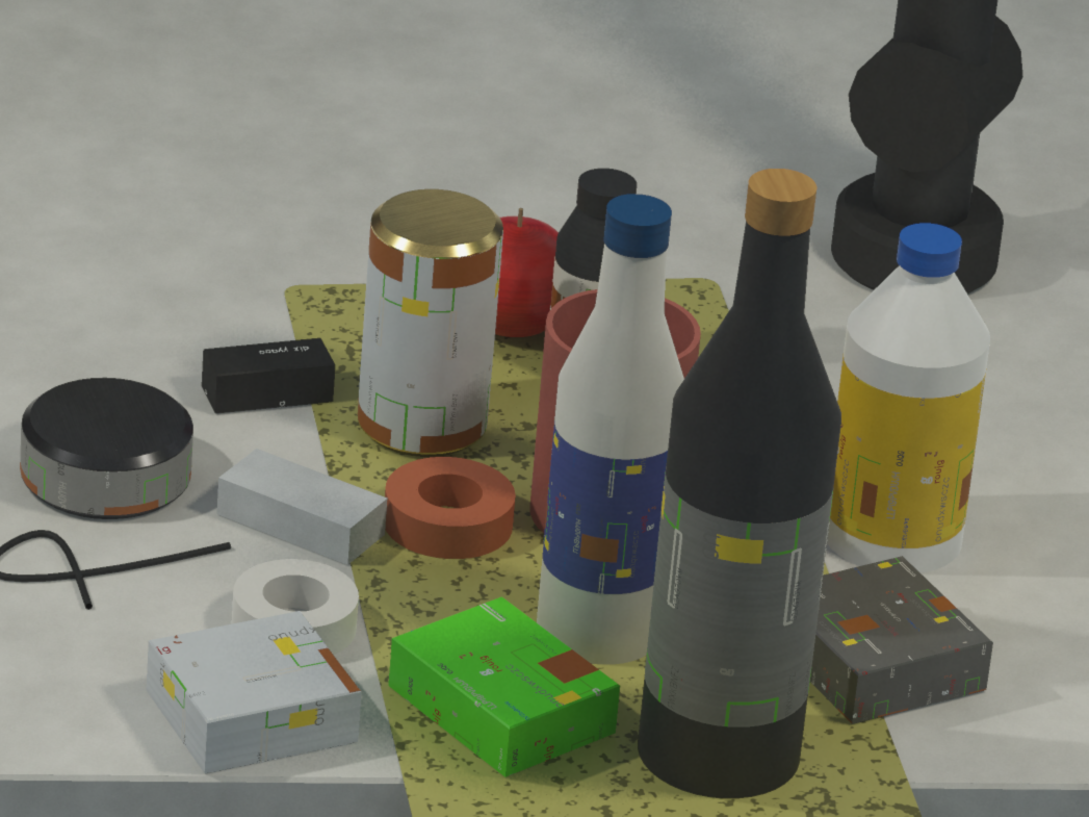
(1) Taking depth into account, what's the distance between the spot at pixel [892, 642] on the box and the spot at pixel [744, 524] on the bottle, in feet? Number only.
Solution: 0.6
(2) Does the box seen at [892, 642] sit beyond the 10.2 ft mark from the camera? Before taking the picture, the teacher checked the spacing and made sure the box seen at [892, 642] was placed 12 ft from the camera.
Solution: Yes.
